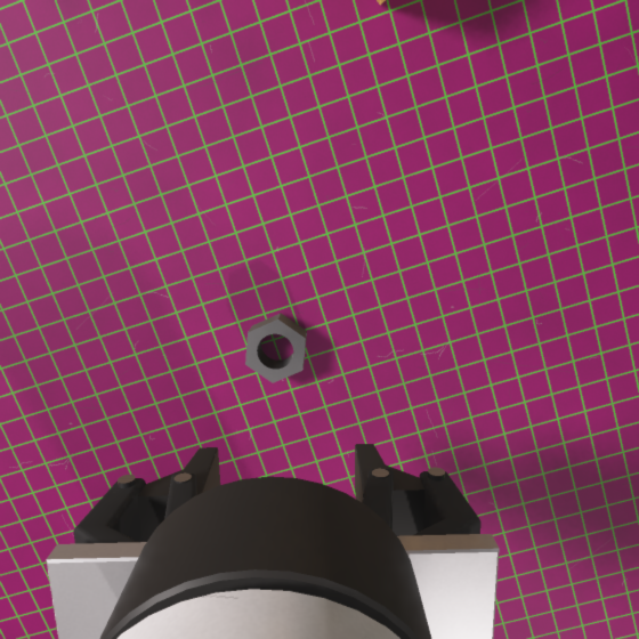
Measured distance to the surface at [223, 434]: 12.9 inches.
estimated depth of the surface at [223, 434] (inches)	12.9
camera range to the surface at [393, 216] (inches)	11.7
